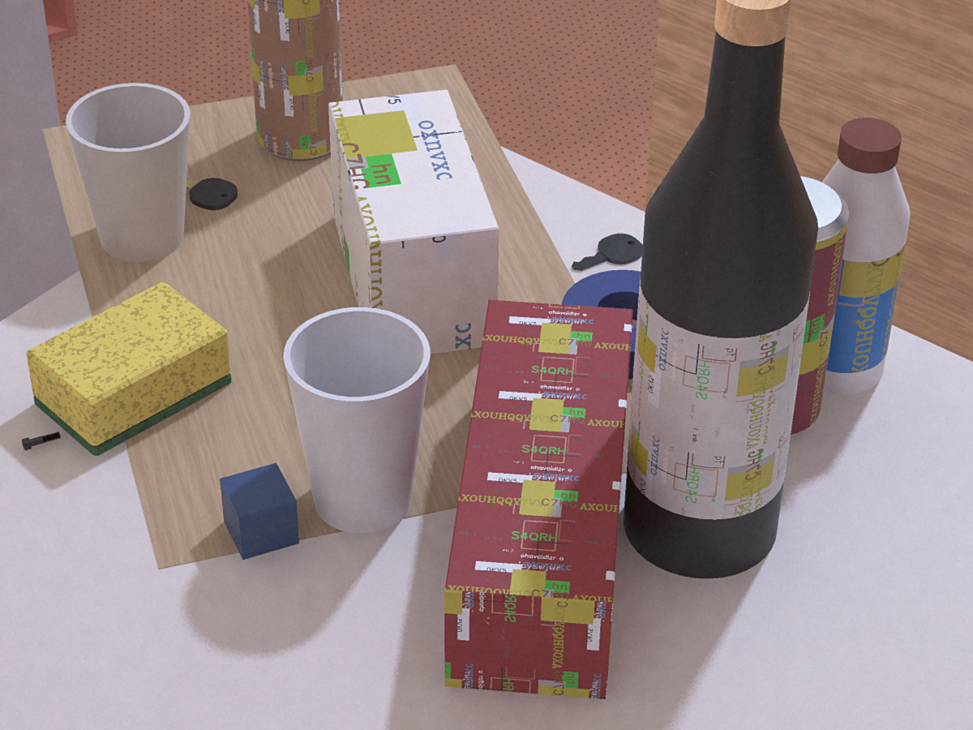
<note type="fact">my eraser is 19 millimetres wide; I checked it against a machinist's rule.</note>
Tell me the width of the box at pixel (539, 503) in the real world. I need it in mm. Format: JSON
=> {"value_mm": 73}
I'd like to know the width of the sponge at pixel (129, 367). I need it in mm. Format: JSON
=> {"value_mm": 65}
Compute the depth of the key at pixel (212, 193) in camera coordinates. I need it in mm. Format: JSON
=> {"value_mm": 1265}
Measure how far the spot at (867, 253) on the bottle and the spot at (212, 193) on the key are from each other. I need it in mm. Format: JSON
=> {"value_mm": 402}
